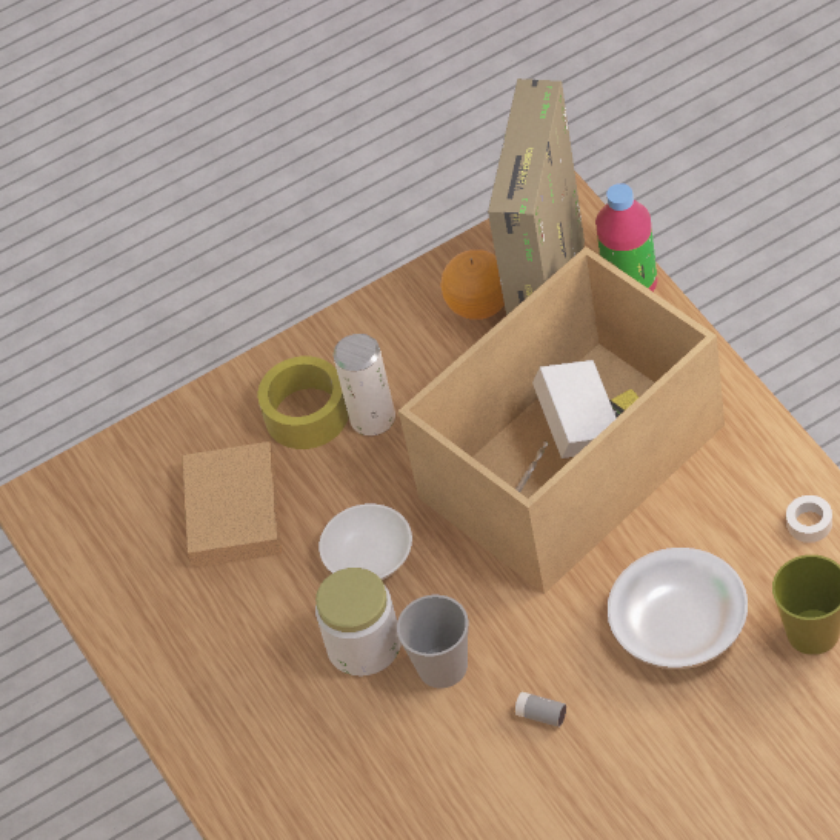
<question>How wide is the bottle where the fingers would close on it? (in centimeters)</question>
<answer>6 cm</answer>
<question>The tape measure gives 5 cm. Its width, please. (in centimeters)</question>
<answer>5 cm</answer>
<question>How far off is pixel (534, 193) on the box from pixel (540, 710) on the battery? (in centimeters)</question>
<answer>47 cm</answer>
